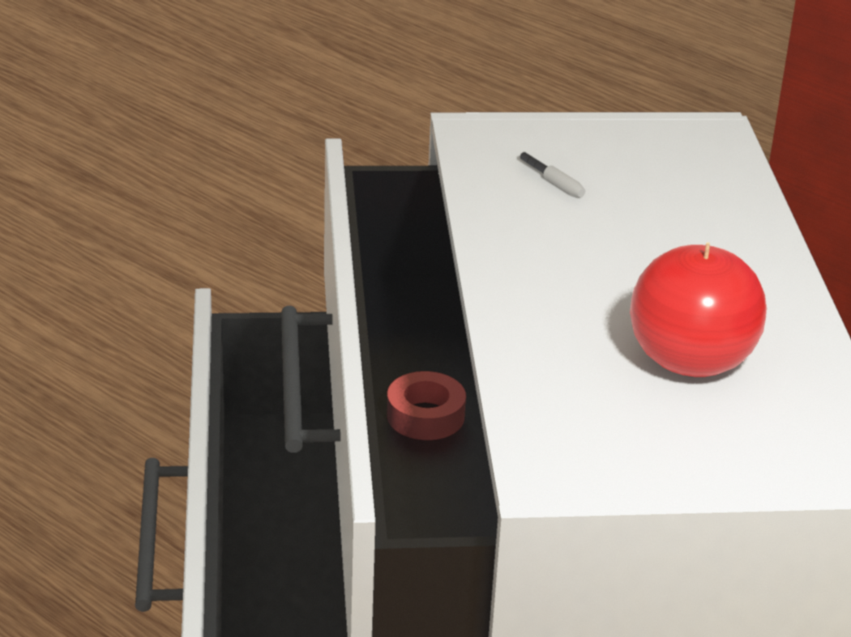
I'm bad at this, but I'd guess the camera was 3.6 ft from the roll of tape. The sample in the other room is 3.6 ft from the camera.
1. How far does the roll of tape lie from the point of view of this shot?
Roughly 4.2 ft from the viewpoint.
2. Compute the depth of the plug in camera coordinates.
It's roughly 4.3 ft from the lens.
